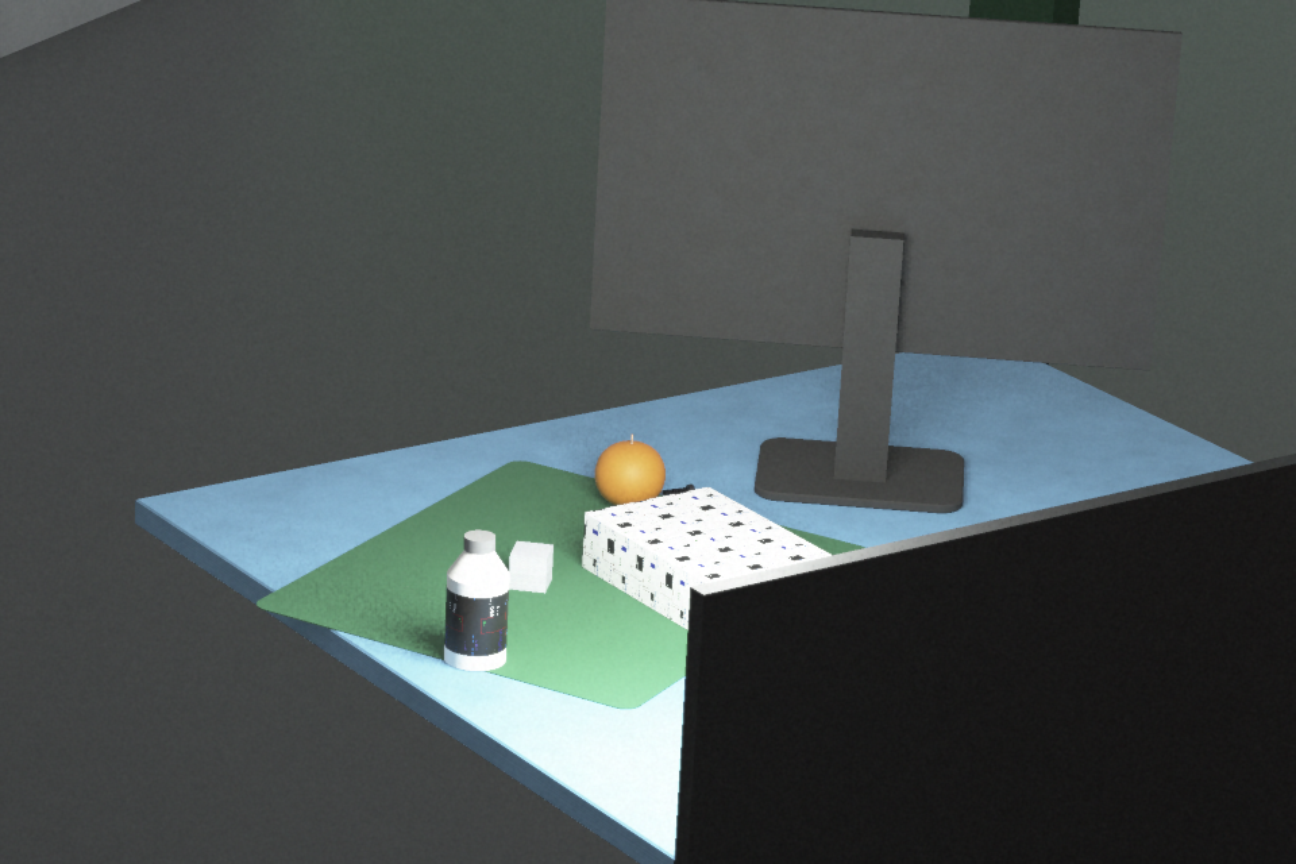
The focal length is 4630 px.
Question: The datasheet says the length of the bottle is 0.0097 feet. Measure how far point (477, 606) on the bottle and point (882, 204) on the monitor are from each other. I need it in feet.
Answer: 2.4 feet

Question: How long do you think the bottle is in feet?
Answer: That 0.0097 feet doesn't fit this picture. I'd estimate 0.4 feet.

